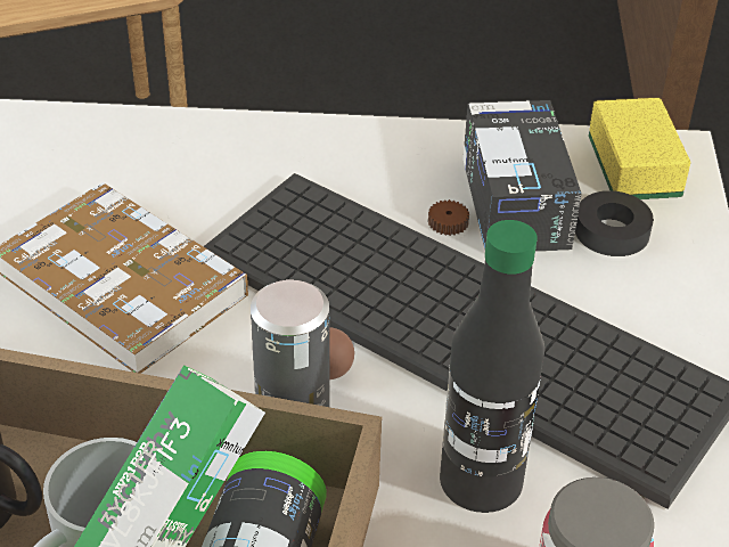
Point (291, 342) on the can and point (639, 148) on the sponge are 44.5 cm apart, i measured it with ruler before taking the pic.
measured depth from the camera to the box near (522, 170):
110.5 cm.
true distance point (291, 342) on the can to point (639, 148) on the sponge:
44.5 cm.
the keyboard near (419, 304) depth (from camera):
105.2 cm.
